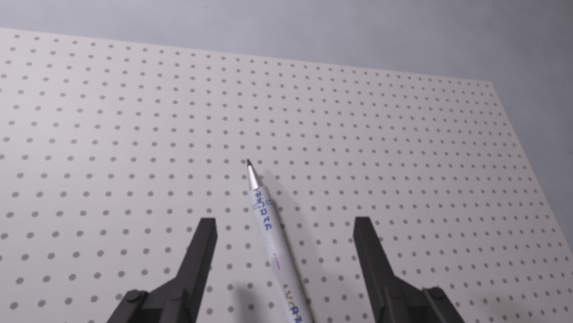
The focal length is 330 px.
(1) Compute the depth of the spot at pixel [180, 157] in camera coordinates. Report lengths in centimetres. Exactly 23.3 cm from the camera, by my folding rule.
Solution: 23.3
